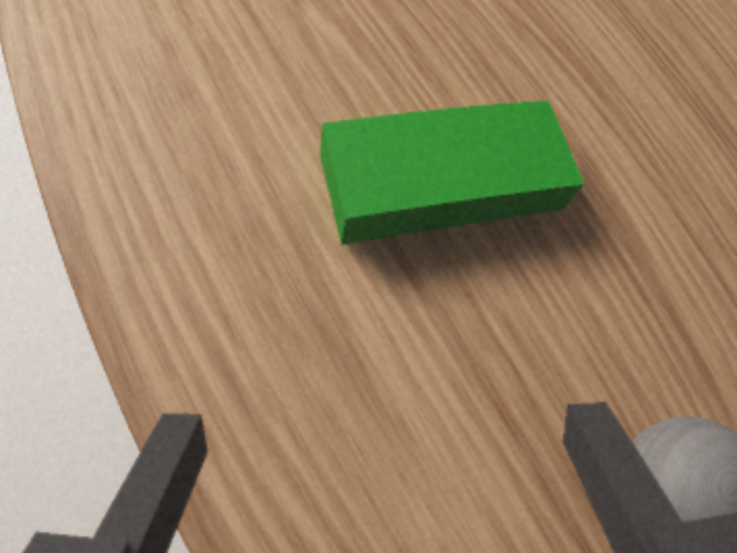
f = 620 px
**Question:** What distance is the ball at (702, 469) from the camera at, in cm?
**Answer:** 20 centimeters

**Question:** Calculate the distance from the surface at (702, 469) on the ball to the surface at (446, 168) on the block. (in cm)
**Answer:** 16.8 centimeters

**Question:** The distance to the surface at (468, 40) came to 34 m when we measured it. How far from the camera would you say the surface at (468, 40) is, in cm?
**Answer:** It looks closer to 34.5 centimeters, so I'd double-check that 34 m.

